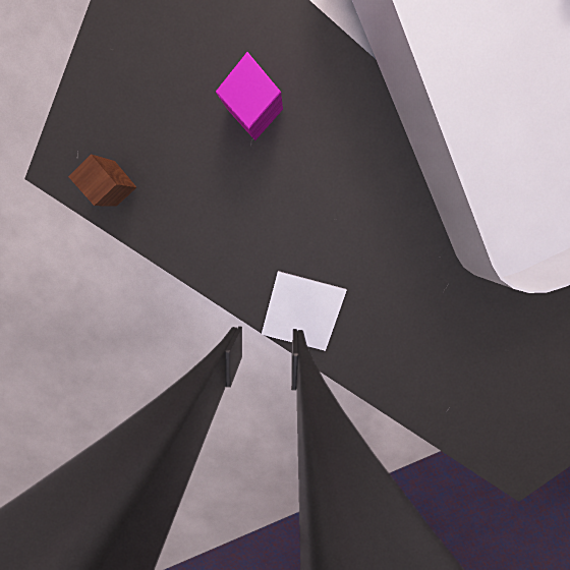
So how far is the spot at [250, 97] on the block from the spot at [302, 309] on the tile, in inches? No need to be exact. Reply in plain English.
Roughly 7 inches.
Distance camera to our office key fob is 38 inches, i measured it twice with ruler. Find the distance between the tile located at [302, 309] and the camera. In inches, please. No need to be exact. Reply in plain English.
It's roughly 9 inches from the lens.
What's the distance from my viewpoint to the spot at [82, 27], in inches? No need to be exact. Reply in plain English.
Somewhere near 7 inches.
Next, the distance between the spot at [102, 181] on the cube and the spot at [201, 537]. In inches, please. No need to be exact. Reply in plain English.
Around 18 inches, point to point.
